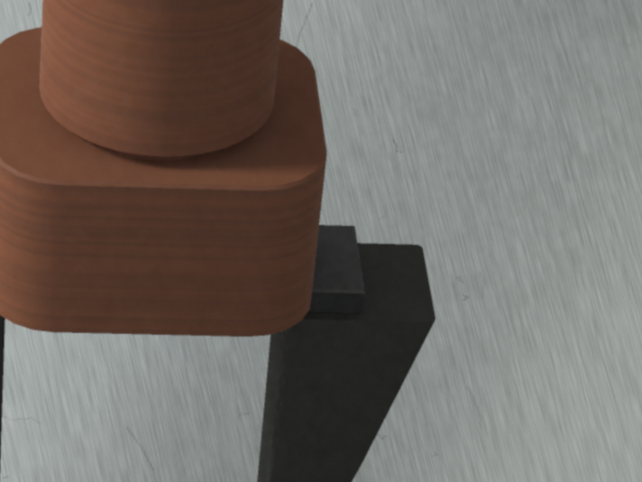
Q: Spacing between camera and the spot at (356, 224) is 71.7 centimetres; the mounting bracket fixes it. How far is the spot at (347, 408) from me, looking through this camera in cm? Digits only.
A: 44.4
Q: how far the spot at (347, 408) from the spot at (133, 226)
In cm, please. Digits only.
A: 5.6
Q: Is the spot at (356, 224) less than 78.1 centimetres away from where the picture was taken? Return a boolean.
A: true
